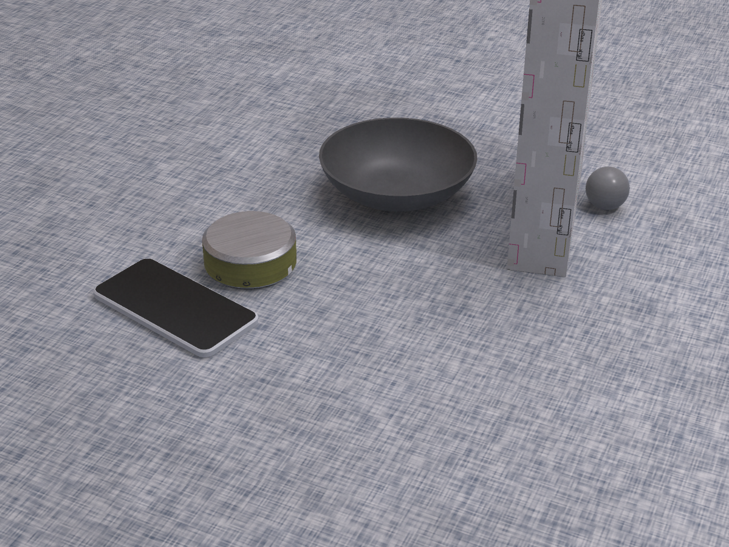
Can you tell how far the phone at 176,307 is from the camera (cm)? Around 107.3 cm.
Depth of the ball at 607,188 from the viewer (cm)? Around 119.3 cm.
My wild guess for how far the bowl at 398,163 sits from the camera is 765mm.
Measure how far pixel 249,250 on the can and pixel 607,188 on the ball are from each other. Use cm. Around 35.6 cm.
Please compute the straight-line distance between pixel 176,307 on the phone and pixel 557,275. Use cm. Around 34.6 cm.
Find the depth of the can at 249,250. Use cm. Around 109.8 cm.
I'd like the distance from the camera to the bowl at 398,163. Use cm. Around 128.3 cm.
